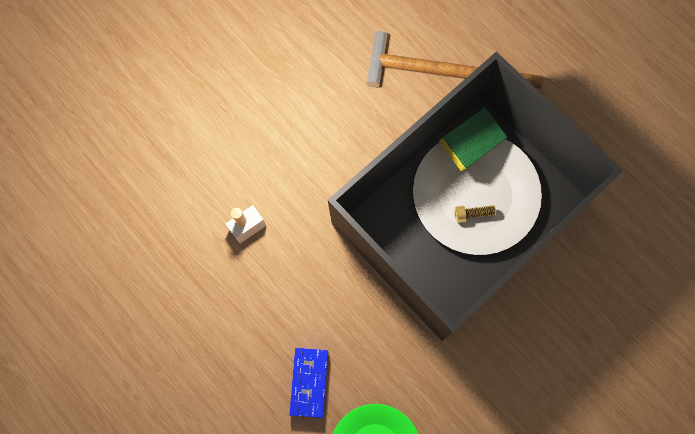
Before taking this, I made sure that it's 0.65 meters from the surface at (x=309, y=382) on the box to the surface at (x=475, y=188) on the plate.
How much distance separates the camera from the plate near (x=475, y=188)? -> 1.93 meters
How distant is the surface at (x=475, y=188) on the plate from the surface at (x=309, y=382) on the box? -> 0.65 meters
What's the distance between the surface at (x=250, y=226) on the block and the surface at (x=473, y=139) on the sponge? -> 0.6 meters
